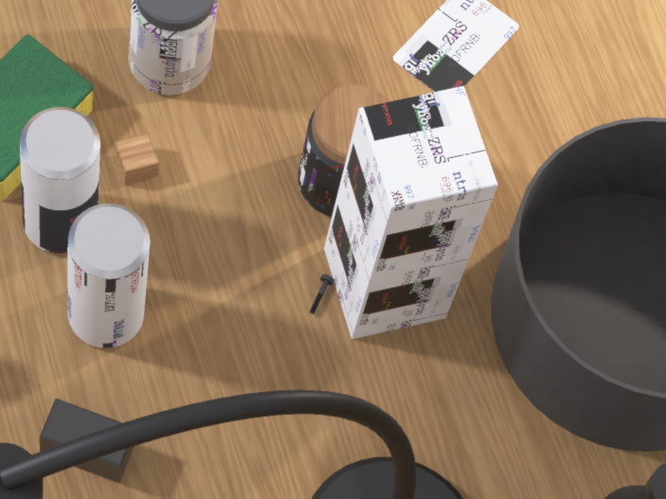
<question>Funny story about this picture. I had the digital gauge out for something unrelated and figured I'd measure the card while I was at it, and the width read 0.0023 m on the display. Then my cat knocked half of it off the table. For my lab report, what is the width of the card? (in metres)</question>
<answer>About 0.05 m, going by the photo. Is 0.0023 m a typo?</answer>
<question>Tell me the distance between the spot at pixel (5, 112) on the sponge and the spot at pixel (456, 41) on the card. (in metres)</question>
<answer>0.34 m</answer>
